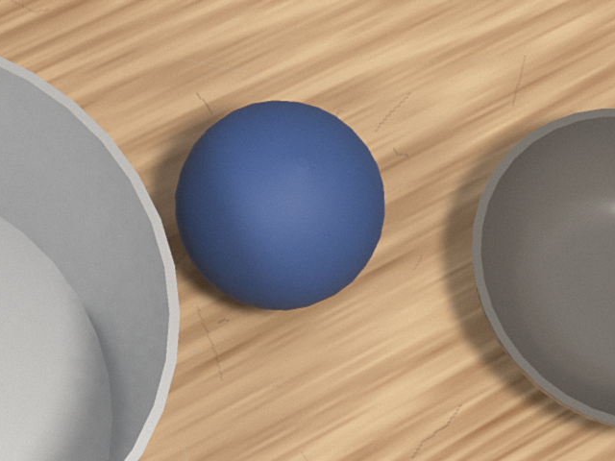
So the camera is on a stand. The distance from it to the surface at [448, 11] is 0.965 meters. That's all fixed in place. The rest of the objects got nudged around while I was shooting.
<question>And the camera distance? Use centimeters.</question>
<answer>96.5cm.</answer>
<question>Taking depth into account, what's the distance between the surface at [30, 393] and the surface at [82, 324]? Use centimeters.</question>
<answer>2.9cm.</answer>
